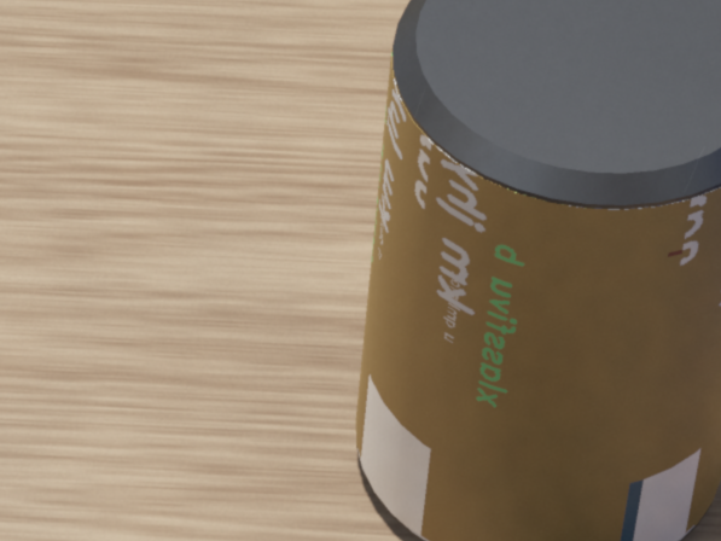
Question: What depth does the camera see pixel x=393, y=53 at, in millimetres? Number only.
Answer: 756

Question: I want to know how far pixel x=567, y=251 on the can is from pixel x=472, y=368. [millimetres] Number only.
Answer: 39

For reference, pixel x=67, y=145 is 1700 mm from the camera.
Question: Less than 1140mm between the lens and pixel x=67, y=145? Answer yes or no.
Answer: No.

